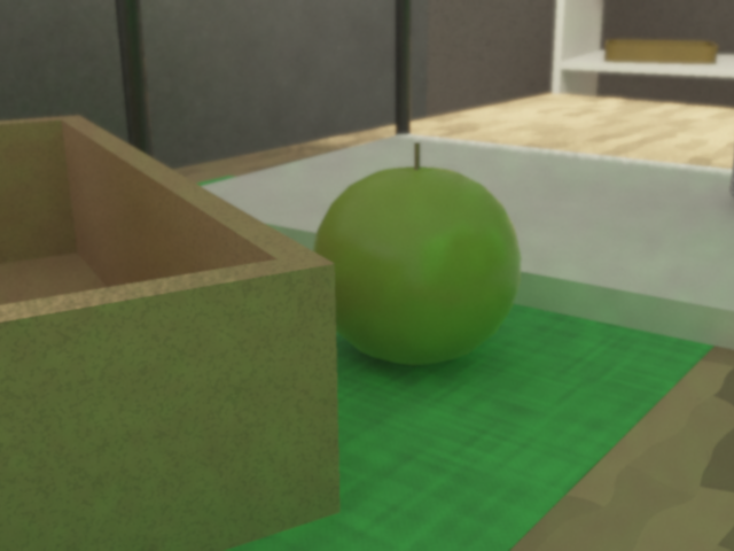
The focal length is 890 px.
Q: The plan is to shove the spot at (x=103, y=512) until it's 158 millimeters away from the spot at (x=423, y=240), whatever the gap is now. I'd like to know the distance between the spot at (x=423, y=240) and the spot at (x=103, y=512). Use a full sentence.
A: Between the spot at (x=423, y=240) and the spot at (x=103, y=512), the distance is 143 millimeters.
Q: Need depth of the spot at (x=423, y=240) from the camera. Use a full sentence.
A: Measured from the camera, the spot at (x=423, y=240) is 311 millimeters away.
